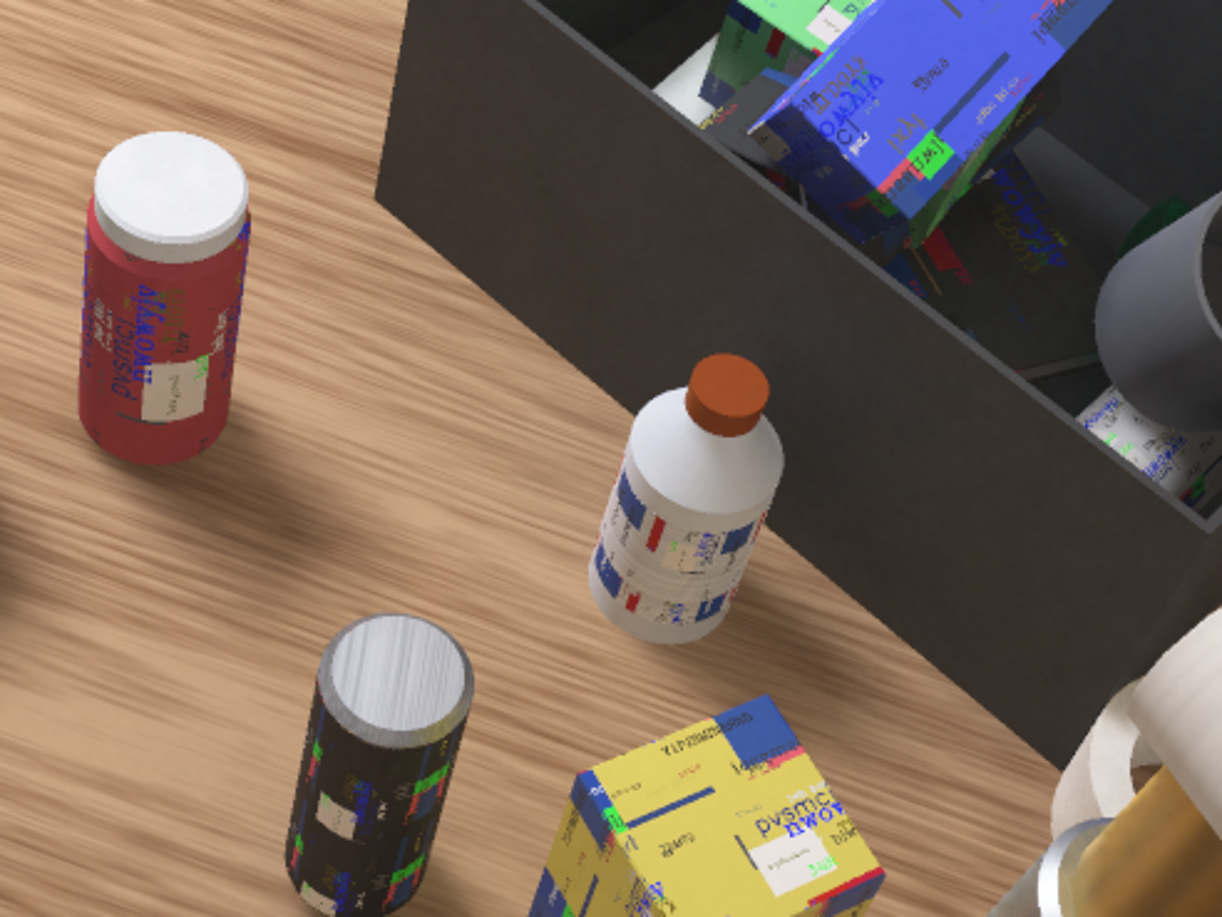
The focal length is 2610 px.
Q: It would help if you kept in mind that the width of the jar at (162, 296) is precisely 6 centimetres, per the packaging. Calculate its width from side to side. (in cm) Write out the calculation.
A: True size ≈ 6.0 cm (given)
There's nothing to calculate: the width is 6.0 cm.
